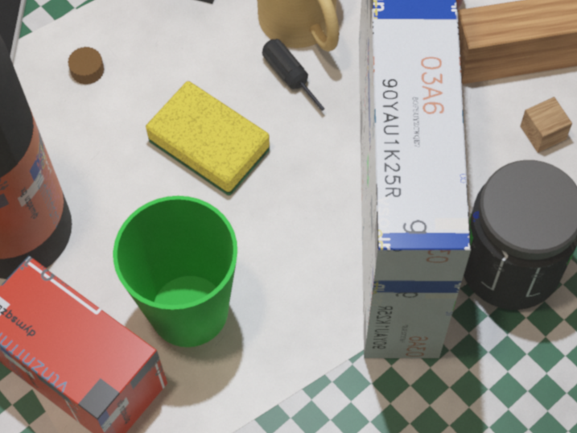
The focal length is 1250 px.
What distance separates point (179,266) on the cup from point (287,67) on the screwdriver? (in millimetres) Around 196mm, point to point.
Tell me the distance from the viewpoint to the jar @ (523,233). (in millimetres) Around 873mm.
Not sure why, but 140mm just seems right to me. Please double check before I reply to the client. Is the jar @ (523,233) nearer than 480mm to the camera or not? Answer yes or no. No.
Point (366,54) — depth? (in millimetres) 923mm, roughly.
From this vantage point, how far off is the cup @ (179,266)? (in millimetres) Estimated at 961mm.
